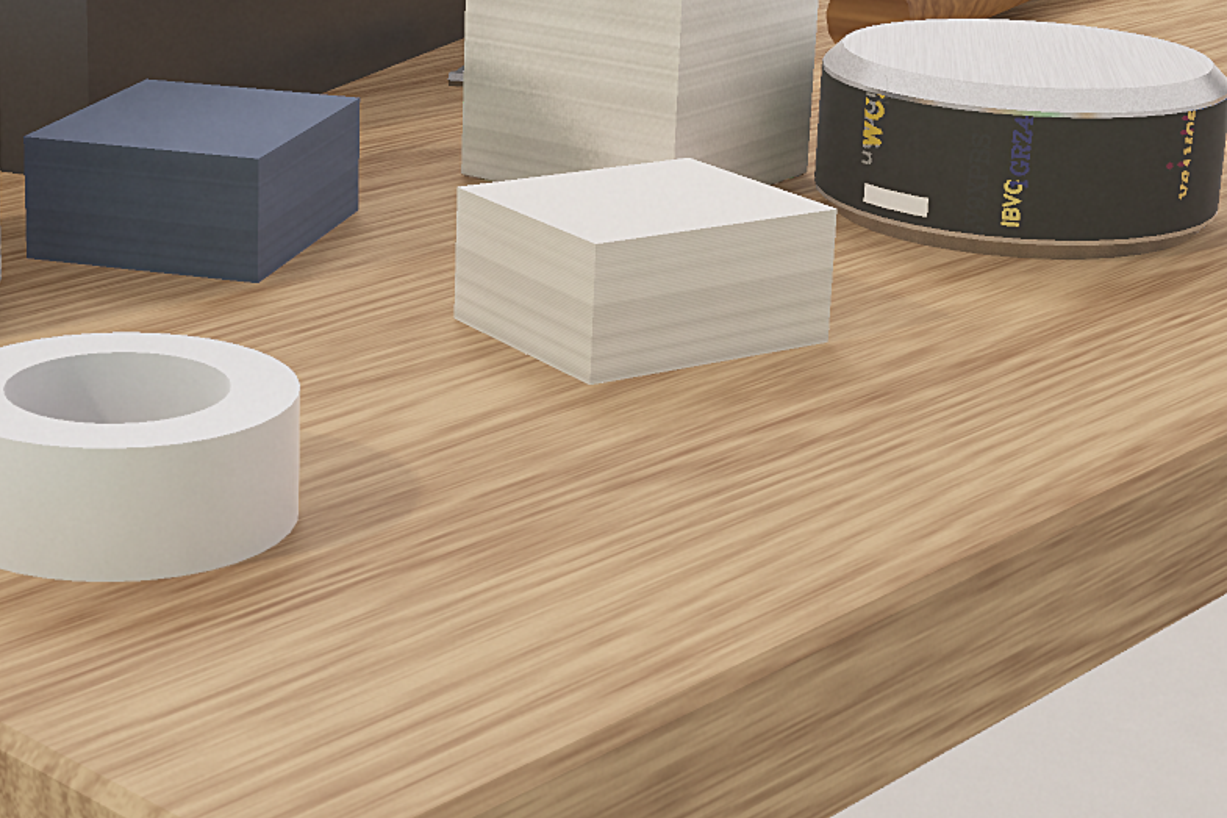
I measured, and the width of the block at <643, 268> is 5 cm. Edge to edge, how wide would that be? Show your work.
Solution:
True span = 5.0 cm (your figure)
There's nothing to calculate: the width is 5.0 cm.
